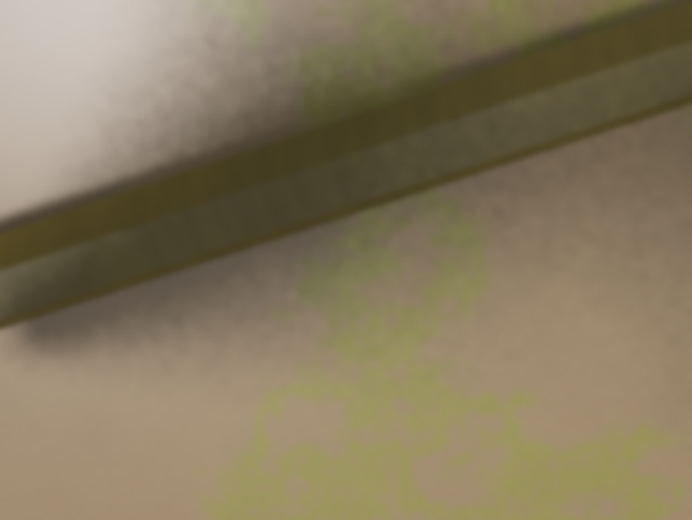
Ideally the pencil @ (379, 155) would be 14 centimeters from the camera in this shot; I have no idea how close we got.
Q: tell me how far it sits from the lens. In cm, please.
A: 11 centimeters
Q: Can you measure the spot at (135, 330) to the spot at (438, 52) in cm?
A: 4 centimeters
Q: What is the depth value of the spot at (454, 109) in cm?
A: 11 centimeters
